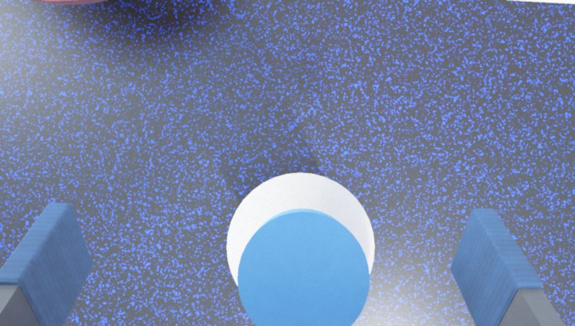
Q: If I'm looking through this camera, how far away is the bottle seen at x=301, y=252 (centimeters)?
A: 9.1
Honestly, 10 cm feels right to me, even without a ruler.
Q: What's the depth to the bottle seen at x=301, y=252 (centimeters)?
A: 9.1
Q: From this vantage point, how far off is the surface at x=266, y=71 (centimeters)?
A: 24.8
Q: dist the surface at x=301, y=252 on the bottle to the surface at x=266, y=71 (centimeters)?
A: 17.5
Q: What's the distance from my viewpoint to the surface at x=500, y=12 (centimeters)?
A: 24.7
